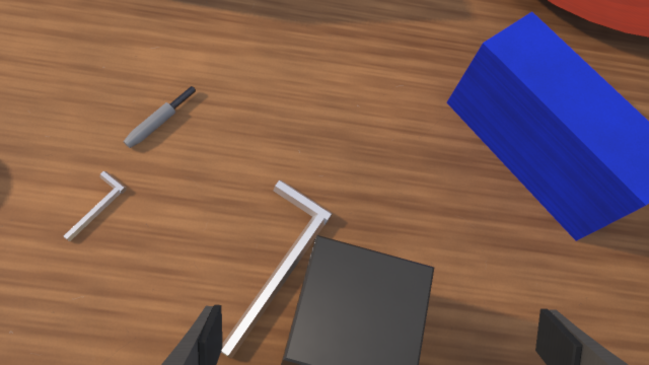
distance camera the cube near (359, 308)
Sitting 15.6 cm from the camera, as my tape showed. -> 15.6 cm
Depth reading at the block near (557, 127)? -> 19.1 cm
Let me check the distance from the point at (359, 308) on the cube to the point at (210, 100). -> 12.1 cm
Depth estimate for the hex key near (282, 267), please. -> 19.4 cm
